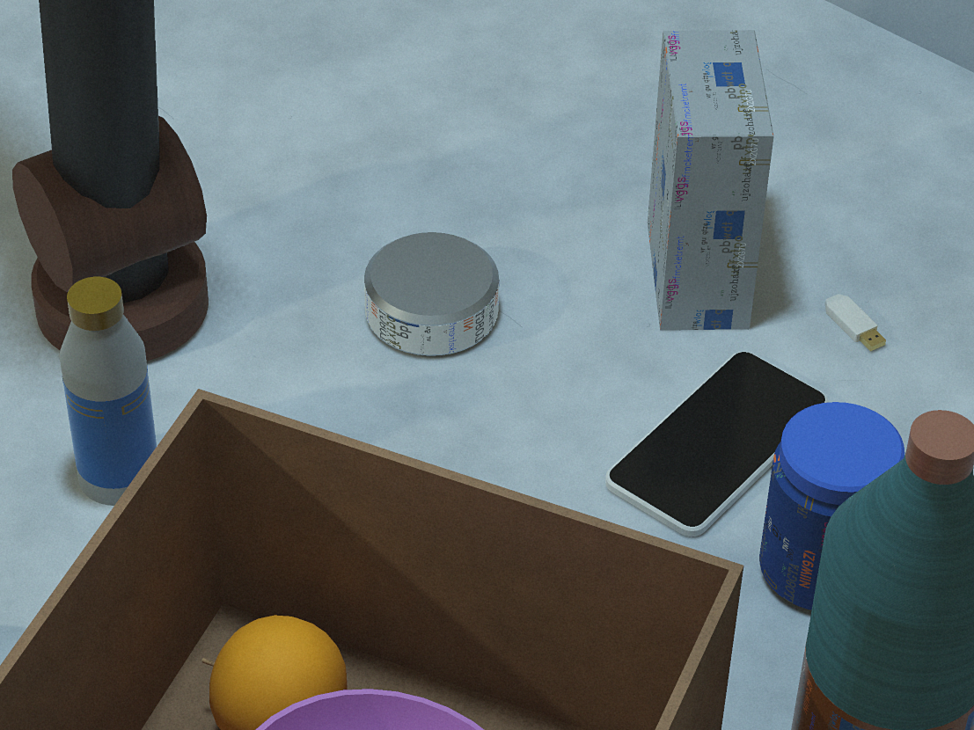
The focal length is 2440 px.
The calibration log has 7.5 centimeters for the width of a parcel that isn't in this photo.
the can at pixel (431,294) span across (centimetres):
8.3
